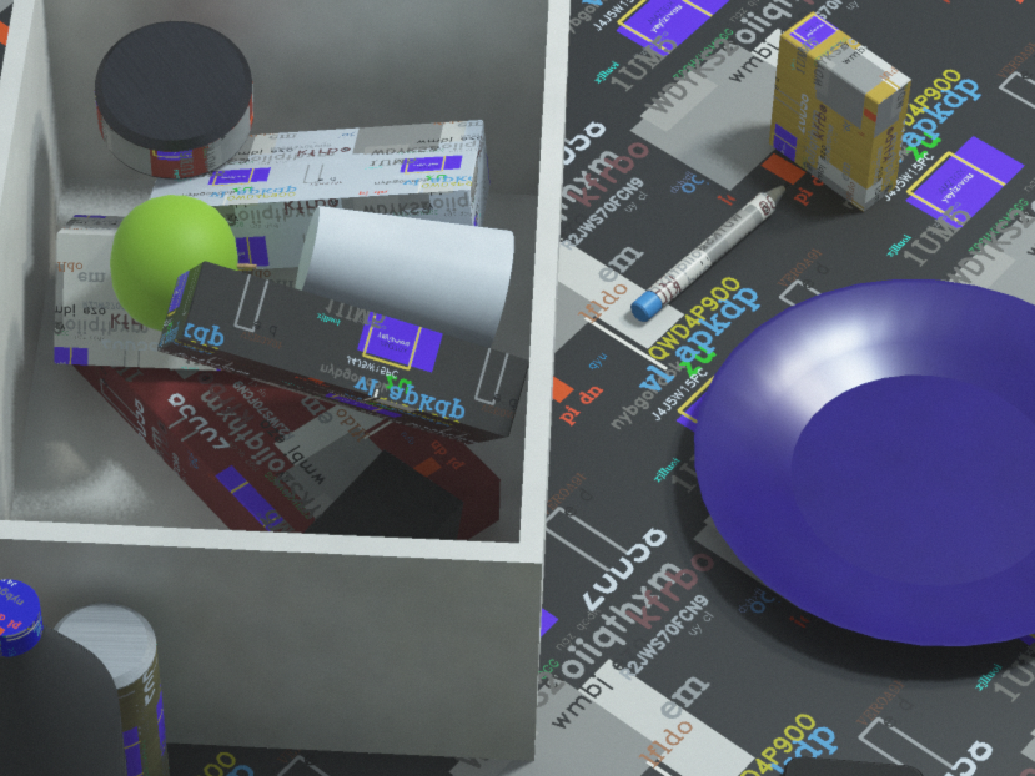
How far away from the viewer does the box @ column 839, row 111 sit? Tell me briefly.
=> Somewhere near 7 feet.
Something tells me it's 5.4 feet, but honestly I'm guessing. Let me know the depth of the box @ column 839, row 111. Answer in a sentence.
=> The box @ column 839, row 111 sits about 7 feet away.
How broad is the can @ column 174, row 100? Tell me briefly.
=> About 0.3 feet.
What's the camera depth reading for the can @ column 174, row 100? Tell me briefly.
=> About 6.6 feet.
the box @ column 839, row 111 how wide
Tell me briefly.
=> Close to 0.3 feet.
